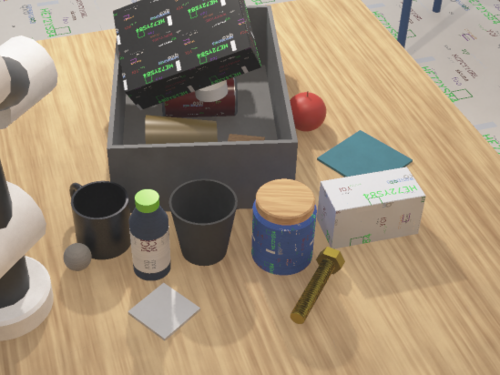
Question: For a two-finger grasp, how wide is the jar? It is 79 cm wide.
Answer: It looks closer to 79 mm, so I'd double-check that 79 cm.

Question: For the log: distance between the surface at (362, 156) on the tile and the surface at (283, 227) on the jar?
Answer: 297 mm.

